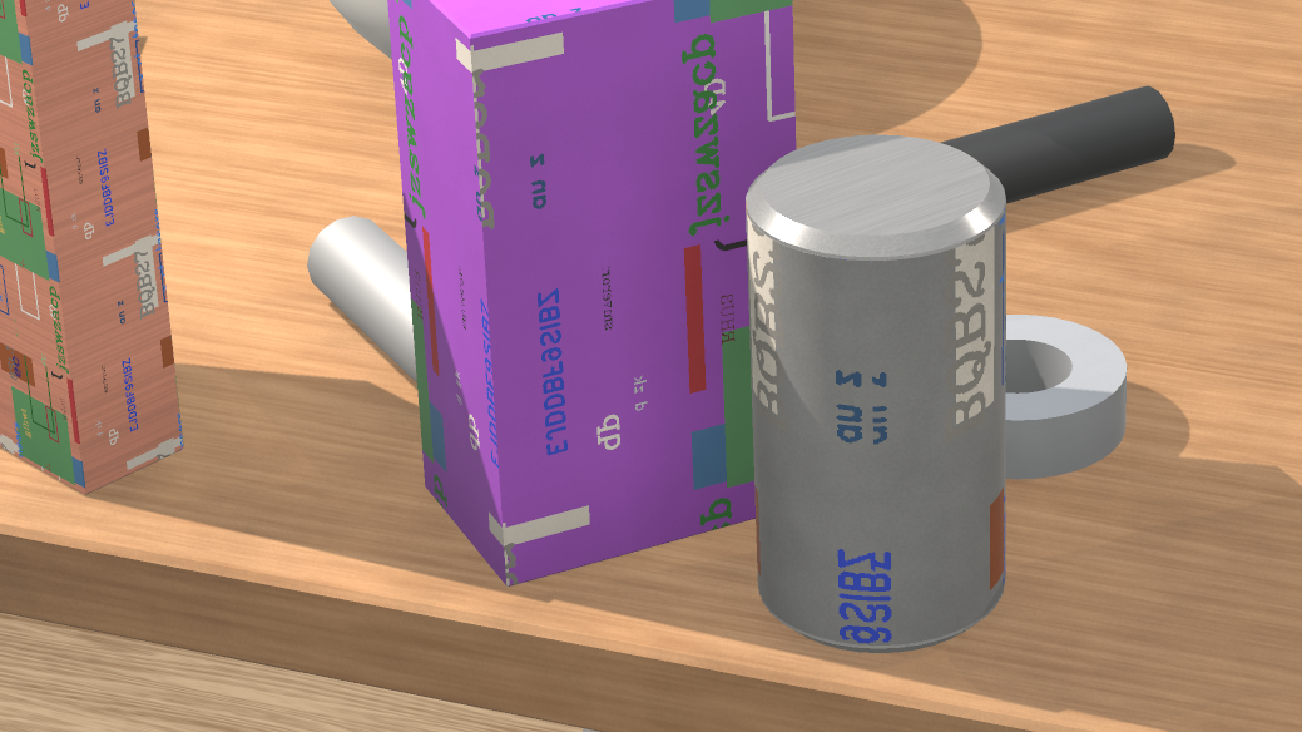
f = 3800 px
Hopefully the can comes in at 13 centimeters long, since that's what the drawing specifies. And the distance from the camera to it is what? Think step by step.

Actual span: about 13.4 cm
Opposite edges: (875, 135), (875, 652)
Span in the image = 652 - 135 = 517 px
Depth = focal length * actual span / span in the image = 3800 * 13.4 / 517 = 98.5 cm
